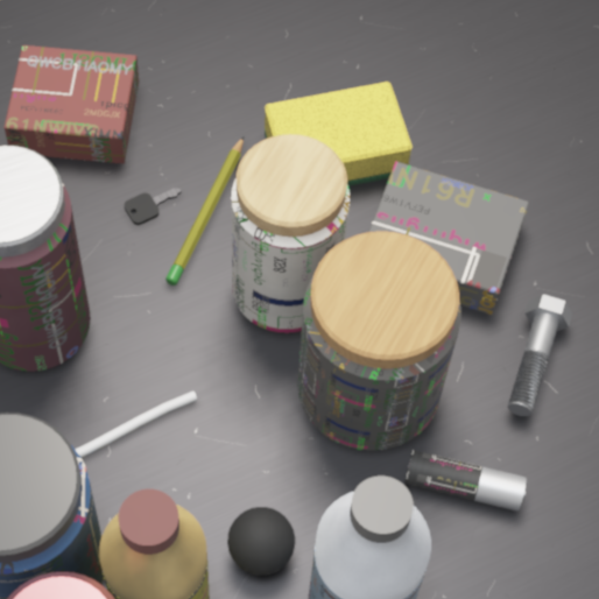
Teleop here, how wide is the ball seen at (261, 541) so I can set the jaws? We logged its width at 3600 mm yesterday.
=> About 38 mm, going by the photo. Is 3600 mm a typo?
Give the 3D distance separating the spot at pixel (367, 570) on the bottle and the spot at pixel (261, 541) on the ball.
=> I'd say 120 mm.
